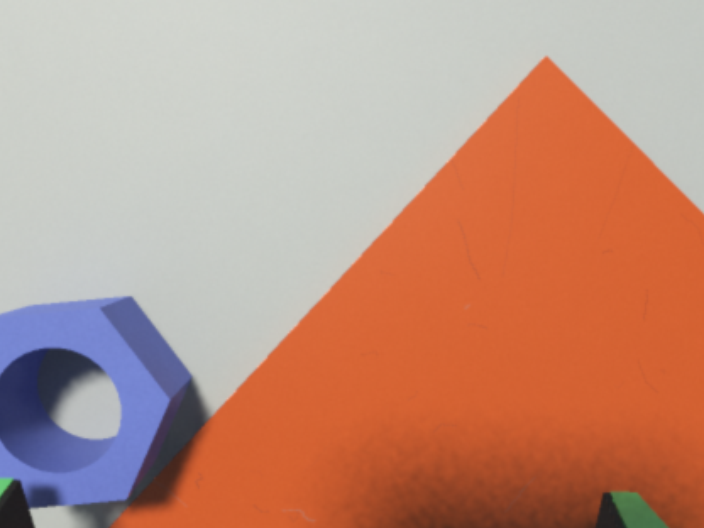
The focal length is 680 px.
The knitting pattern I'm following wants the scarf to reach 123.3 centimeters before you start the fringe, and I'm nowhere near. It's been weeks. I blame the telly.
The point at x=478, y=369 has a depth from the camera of 12.5 centimeters.
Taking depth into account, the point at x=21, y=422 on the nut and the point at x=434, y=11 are 10.2 centimeters apart.
